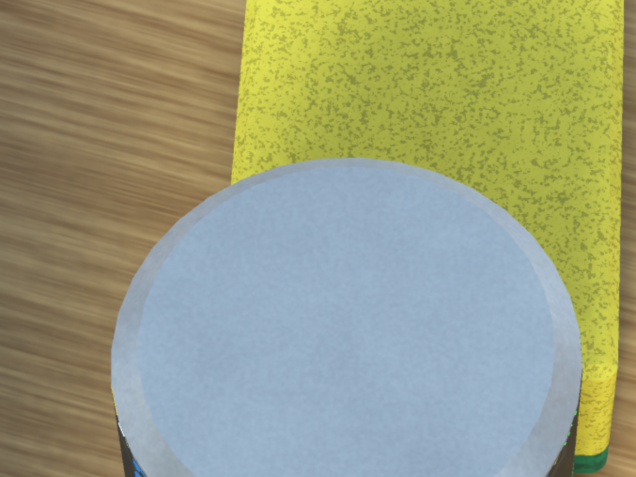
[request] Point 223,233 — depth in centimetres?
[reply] 48.6
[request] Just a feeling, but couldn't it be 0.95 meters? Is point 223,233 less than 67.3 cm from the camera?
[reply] yep
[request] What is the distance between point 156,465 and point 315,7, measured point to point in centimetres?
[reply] 15.7
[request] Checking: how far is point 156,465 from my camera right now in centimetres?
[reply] 47
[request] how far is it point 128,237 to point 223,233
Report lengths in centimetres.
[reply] 14.4
